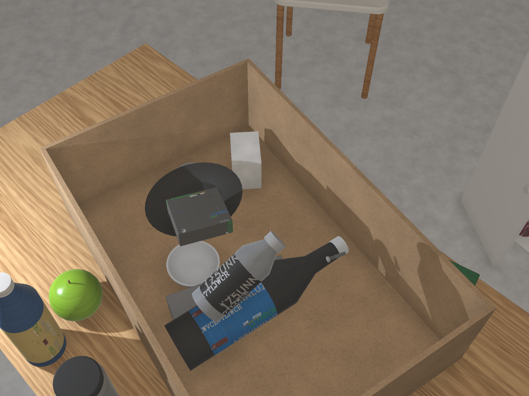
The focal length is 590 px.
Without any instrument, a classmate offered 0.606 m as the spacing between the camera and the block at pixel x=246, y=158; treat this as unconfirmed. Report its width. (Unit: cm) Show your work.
Depth ≈ 105.3 cm
Edges: (232, 161), (260, 159)
Span in the image = sqrt((260 - 232)^2 + (161 - 159)^2) = 28 px
True span = depth * span in the image / focal length = 105.3 * 28 / 590 = 5.0 cm
